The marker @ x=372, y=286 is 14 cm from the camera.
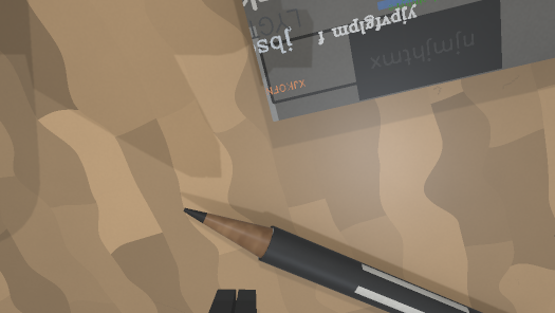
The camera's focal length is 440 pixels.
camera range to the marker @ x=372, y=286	14 cm
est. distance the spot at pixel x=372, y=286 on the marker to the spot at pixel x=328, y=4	8.7 cm
